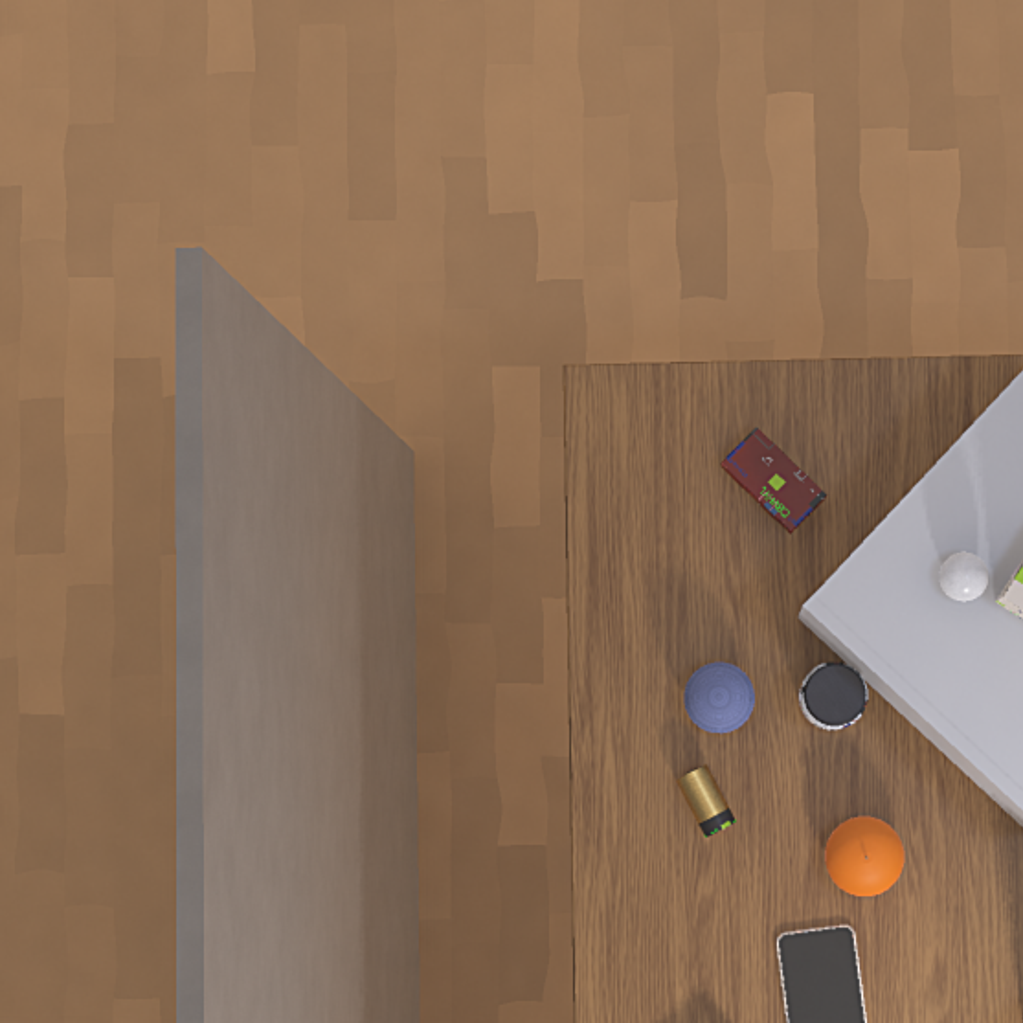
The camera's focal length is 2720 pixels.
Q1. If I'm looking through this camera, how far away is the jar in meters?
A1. The camera is 2.49 meters from the jar.

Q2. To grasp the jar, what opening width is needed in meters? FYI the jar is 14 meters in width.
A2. 14 meters can't be right. It looks like about 0.06 meters.

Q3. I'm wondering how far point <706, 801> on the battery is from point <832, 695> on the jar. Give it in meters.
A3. It comes to 0.16 meters.

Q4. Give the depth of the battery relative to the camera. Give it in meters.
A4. Roughly 2.54 meters.

